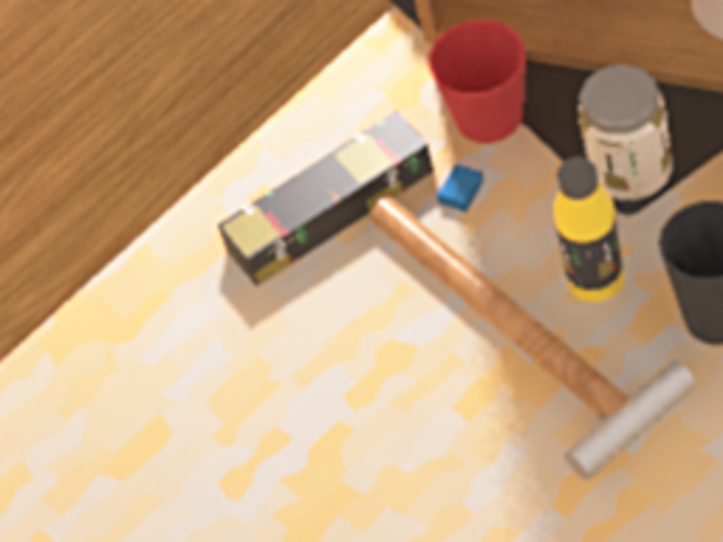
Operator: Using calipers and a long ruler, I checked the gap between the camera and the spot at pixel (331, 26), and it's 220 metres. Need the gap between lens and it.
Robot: It looks closer to 3.05 metres, so I'd double-check that 220 metres.
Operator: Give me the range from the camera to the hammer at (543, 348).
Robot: About 2.27 metres
